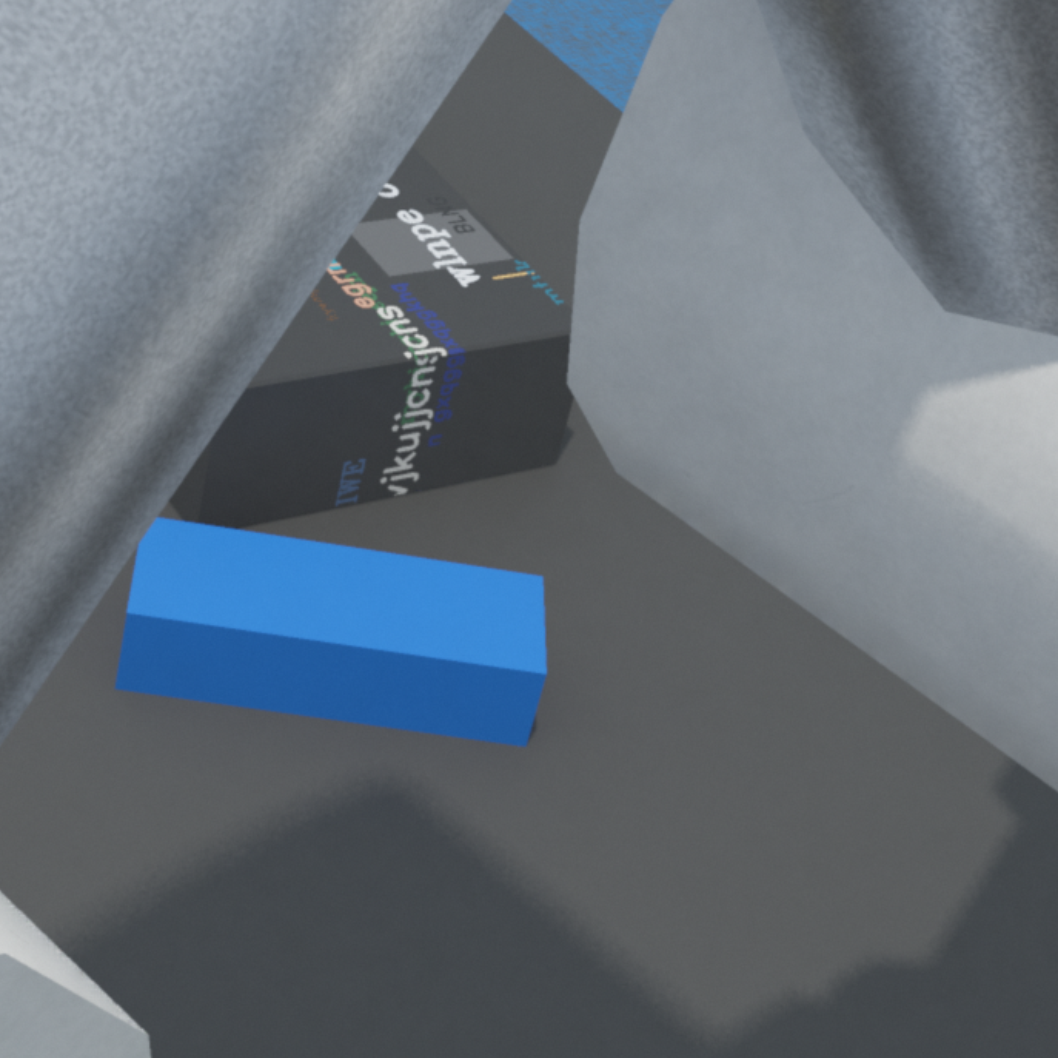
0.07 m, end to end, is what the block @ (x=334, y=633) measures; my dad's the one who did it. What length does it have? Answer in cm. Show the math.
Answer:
Actual span = 7.0 cm (your figure)
Answer: 7.0 cm
